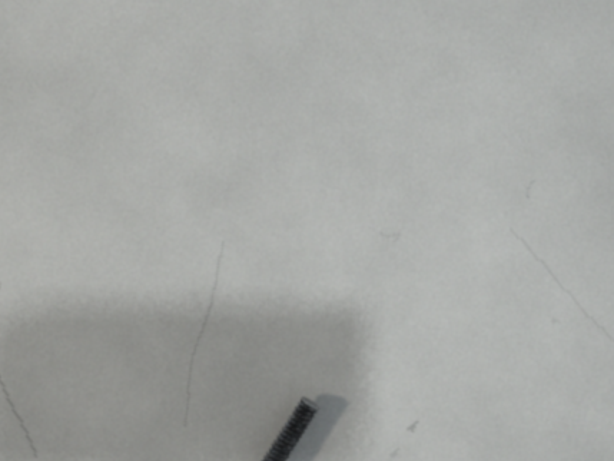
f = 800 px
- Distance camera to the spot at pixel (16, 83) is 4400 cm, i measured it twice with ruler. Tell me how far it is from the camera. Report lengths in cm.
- About 22.6 cm, going by the photo. Is 4400 cm a typo?
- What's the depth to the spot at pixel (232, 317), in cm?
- 22.2 cm
